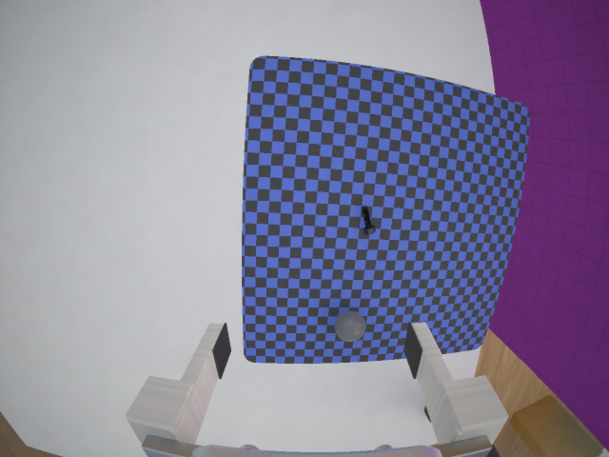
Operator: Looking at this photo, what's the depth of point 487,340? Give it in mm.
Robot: Looks like 1239 mm.
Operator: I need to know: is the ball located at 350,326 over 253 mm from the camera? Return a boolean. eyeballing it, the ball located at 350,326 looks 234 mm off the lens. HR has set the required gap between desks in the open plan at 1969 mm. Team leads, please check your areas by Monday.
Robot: true
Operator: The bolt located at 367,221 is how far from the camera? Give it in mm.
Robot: It's 358 mm away.
